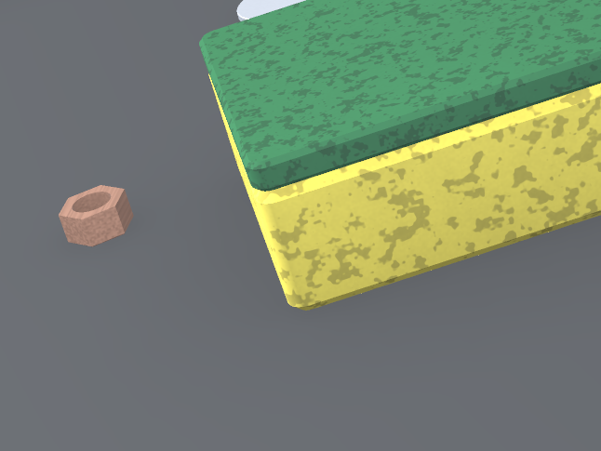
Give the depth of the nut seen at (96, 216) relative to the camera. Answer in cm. 42.8 cm
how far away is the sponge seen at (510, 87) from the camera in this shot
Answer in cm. 36.8 cm
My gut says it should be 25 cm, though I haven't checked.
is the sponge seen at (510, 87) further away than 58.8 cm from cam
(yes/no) No
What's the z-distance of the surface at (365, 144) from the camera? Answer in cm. 36.8 cm
